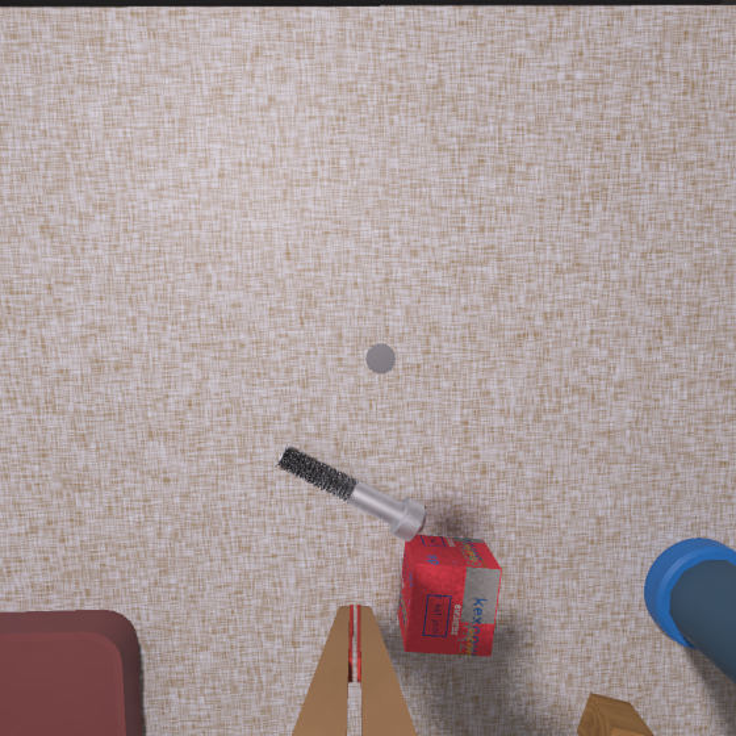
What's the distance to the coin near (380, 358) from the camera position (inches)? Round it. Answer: 16 inches
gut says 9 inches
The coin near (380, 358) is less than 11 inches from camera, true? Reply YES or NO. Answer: NO
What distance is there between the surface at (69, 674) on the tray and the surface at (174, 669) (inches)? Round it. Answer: 3 inches
